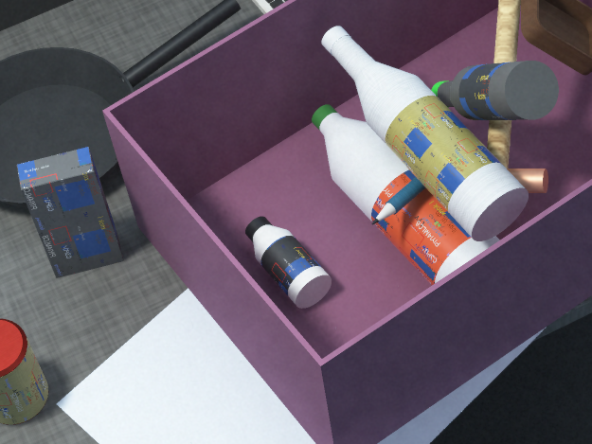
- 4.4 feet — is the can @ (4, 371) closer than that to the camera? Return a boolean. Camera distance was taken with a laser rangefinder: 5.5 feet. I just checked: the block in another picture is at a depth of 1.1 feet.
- False
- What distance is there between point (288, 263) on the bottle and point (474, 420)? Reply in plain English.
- I get 3.4 feet.
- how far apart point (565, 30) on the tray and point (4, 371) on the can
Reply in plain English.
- 2.4 feet
